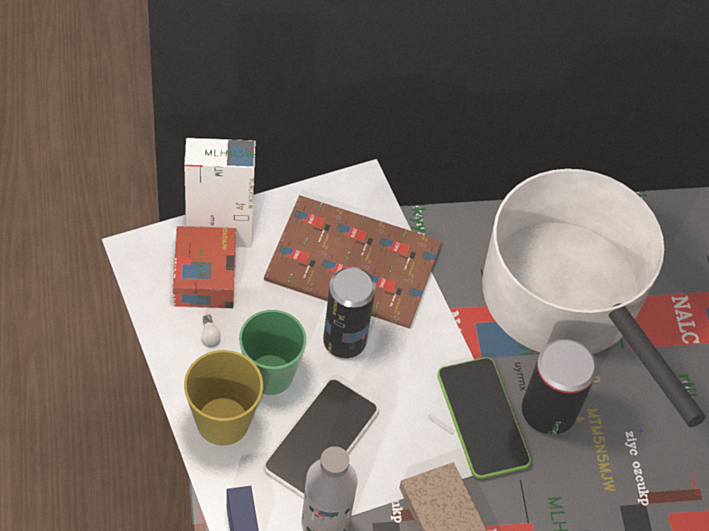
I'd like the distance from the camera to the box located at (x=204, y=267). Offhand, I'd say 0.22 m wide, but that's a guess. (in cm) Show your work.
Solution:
Real size ≈ 7.3 cm
Edges: (174, 266), (234, 268)
Size in pixels = √((234 − 174)² + (268 − 266)²) = 60 px
Focal length ≈ 1620 px
Distance = focal length × real size ÷ size in pixels = 1620 × 7.3 ÷ 60 = 197.1 cm
